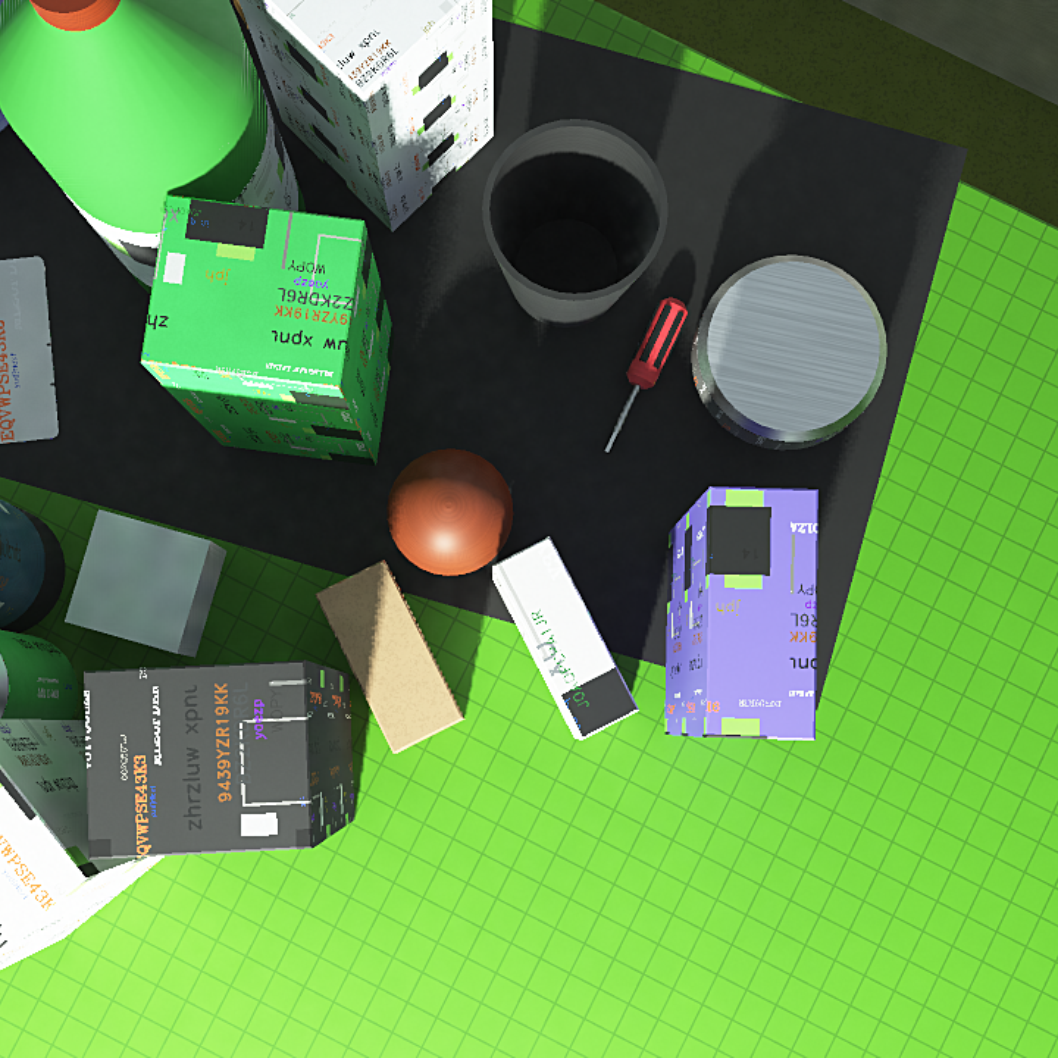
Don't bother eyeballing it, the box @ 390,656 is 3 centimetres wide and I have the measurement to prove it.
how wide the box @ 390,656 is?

3 centimetres

